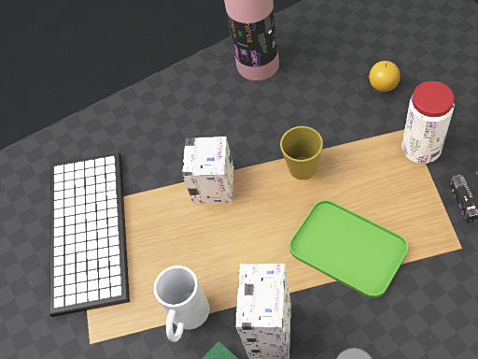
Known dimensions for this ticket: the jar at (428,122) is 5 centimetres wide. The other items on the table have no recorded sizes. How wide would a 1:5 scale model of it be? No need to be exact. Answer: 1 centimetre
